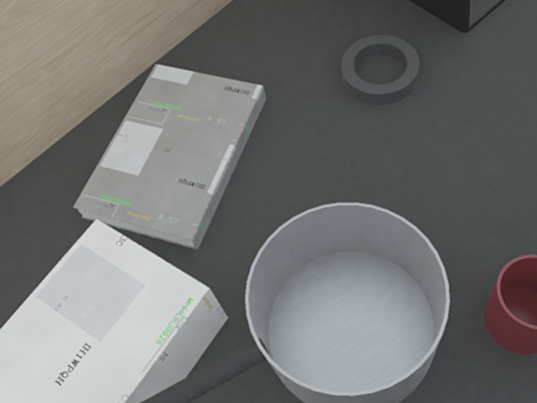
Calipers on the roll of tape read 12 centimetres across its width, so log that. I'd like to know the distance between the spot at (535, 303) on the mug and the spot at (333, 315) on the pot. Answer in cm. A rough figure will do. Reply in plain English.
I get 25 centimetres.
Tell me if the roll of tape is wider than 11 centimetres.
yep
